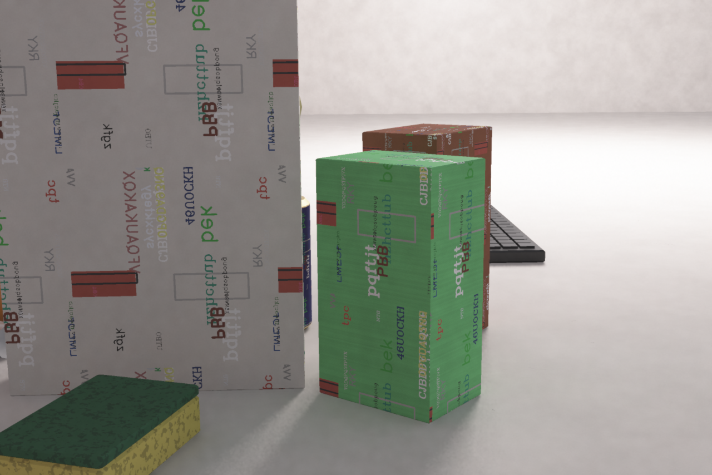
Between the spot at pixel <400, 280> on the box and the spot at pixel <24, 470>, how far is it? 9.4 inches.
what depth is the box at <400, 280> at 22.5 inches.
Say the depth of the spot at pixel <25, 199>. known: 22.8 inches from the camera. 22.8 inches.
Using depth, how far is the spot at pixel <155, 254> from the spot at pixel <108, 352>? 2.9 inches.
